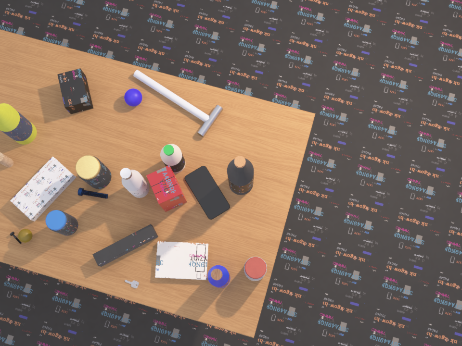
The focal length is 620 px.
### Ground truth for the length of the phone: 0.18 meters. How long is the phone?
The answer is 0.18 meters.

